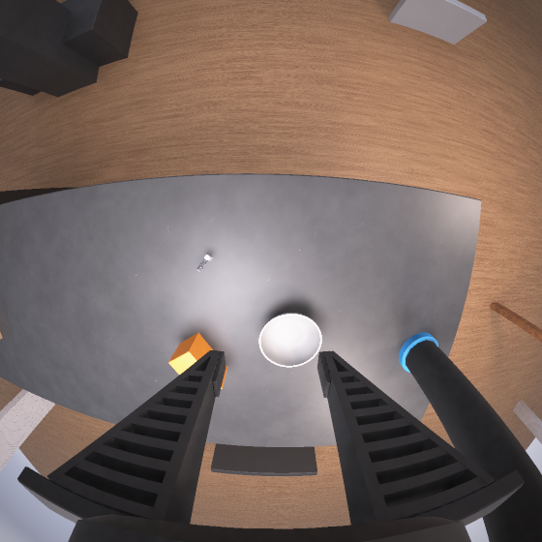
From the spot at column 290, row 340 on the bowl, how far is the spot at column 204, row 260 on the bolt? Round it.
21 cm
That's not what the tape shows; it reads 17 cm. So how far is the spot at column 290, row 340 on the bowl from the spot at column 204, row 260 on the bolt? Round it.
17 cm
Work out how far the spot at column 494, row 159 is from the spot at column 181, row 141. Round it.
150 cm
